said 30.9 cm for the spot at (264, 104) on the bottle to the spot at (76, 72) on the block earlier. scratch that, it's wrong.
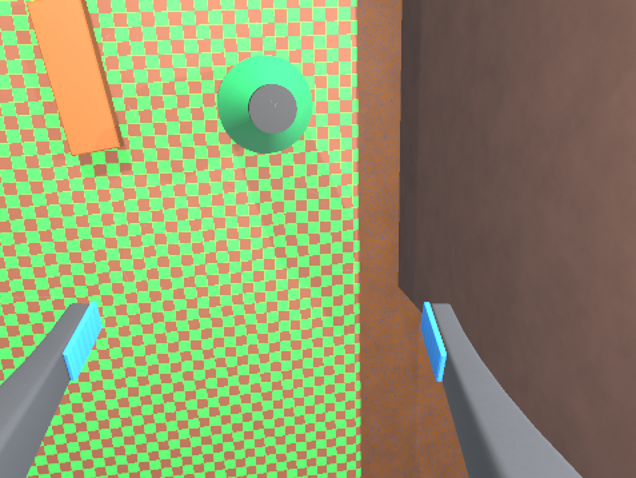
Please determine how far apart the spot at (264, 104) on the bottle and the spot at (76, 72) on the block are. Approximately 22.2 cm
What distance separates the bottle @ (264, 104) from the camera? Approximately 34.2 cm
